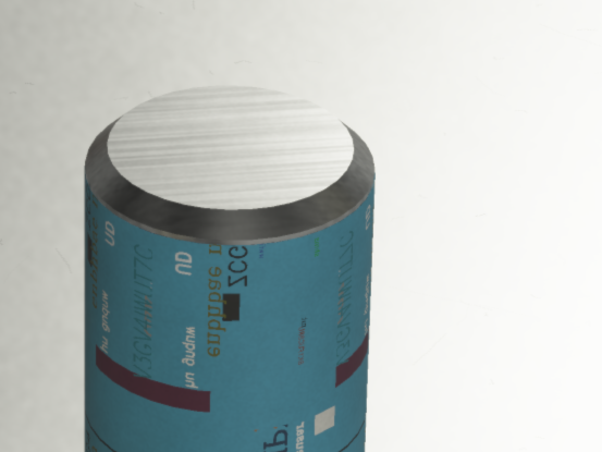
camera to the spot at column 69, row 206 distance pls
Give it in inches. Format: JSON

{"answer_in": 44.6}

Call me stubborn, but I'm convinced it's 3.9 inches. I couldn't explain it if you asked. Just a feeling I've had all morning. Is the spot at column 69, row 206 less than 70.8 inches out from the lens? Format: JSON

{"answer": true}

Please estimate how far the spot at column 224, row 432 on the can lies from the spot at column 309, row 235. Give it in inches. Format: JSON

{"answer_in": 1.7}

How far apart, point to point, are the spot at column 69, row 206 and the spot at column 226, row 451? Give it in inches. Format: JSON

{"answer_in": 9.7}

